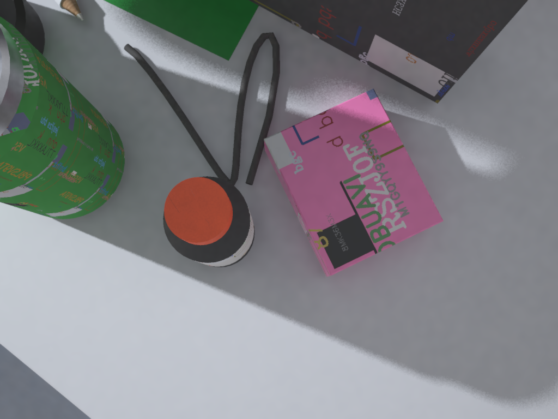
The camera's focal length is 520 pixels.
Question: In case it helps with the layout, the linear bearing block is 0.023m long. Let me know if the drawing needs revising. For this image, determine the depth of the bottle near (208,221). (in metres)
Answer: 0.235m

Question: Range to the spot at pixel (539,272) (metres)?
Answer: 0.332m

